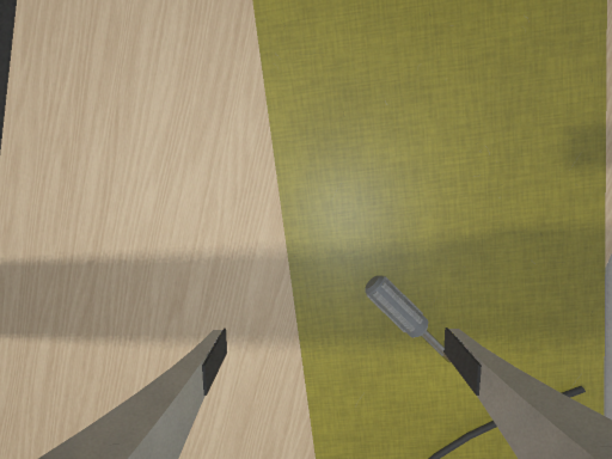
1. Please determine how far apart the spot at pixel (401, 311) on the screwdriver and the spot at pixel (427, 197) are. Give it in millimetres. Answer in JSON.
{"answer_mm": 99}
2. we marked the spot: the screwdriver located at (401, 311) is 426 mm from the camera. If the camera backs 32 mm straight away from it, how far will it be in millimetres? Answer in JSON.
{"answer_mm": 458}
